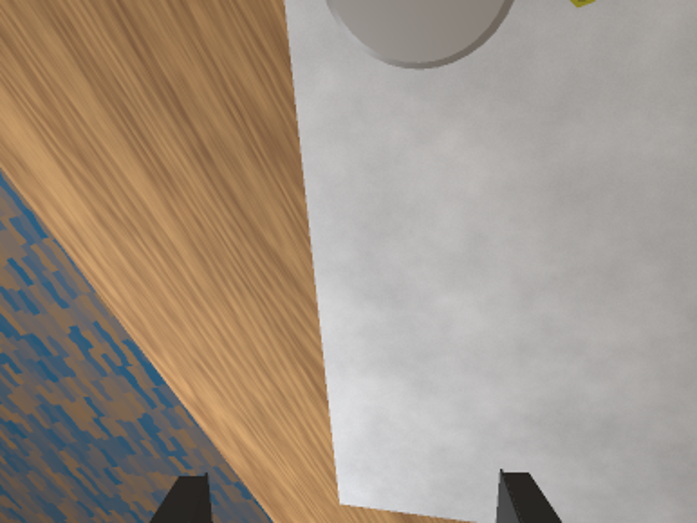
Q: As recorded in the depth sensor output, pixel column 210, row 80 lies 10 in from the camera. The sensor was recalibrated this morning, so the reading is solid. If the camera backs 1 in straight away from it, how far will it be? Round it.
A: 11 in
